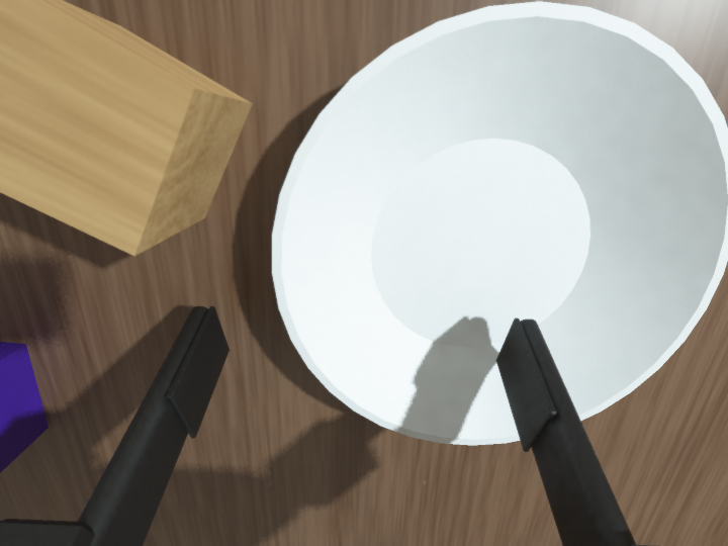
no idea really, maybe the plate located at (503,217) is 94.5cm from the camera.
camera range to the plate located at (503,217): 12.6cm.
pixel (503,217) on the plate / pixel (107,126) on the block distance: 11.5cm.
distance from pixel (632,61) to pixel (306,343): 12.2cm.
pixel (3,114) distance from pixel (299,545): 22cm.
